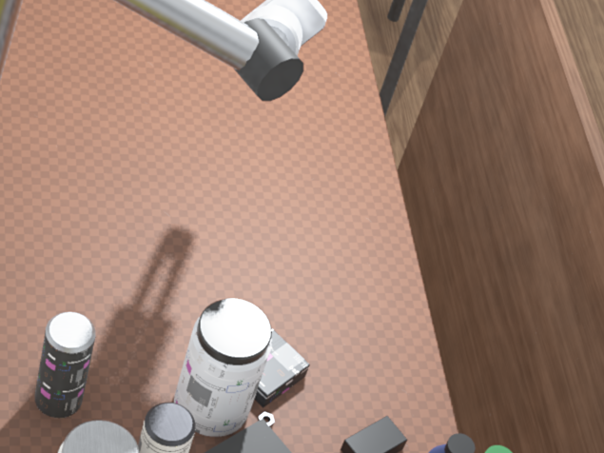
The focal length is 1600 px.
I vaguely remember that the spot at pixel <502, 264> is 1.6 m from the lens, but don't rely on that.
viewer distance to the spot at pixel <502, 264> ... 2.27 m
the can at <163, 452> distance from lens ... 1.65 m
